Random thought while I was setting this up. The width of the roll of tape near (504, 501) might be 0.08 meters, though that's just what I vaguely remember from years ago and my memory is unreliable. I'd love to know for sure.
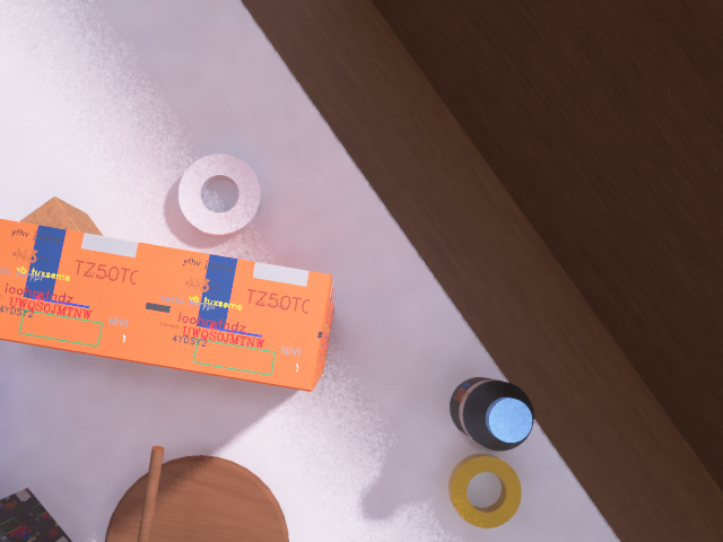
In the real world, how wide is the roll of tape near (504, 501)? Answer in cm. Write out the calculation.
Depth ≈ 62.7 cm
Edges: (453, 469), (515, 511)
Apparent span = √((515 - 453)² + (511 - 469)²) = 75 px
Focal length ≈ 780 px
Actual span = depth · apparent span / focal length = 62.7 · 75 / 780 = 6.0 cm
